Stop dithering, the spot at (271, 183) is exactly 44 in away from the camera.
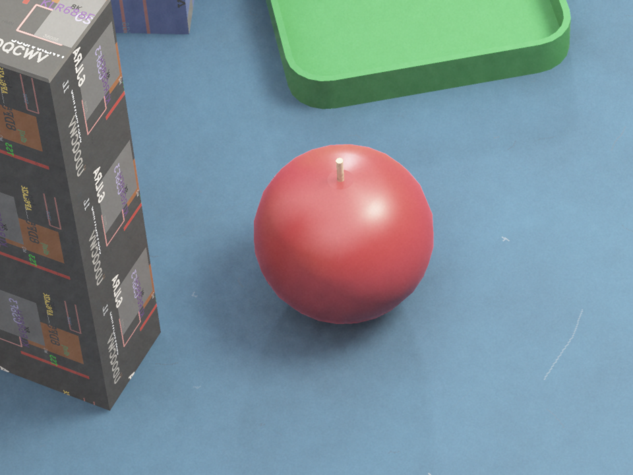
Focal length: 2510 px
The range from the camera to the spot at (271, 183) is 44 in.
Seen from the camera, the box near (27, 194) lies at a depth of 40 in.
